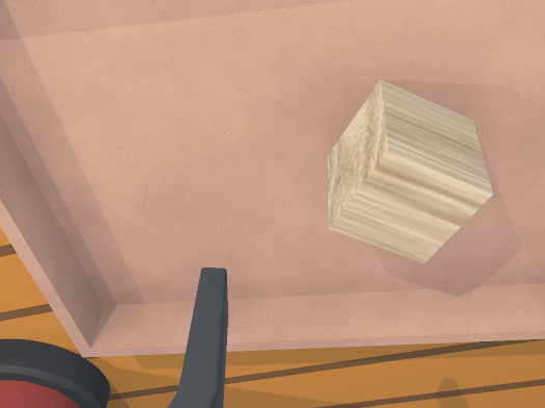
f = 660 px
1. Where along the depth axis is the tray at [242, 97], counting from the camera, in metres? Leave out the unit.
0.248
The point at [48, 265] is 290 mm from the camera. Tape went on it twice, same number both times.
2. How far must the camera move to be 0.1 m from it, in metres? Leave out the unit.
0.19
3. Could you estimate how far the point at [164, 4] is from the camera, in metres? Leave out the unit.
0.223
